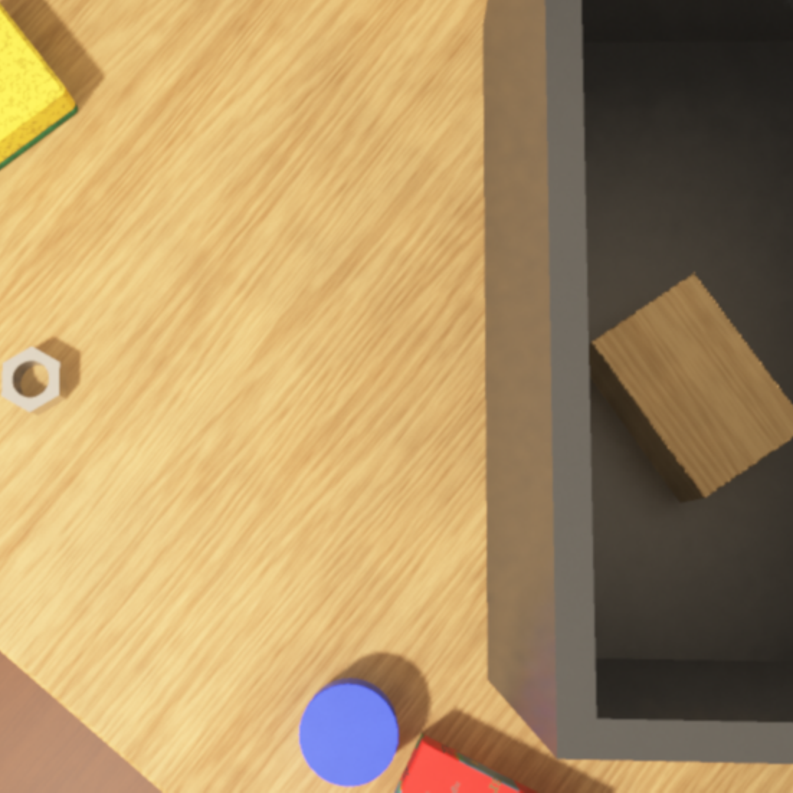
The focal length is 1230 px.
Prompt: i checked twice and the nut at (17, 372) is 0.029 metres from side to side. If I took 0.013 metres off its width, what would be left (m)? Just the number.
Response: 0.016

